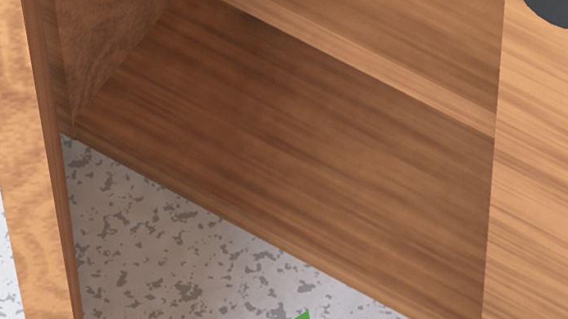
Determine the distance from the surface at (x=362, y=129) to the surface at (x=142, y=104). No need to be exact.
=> ~9cm
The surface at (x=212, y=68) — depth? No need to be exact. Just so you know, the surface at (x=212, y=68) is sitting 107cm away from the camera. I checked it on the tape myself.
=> 107cm
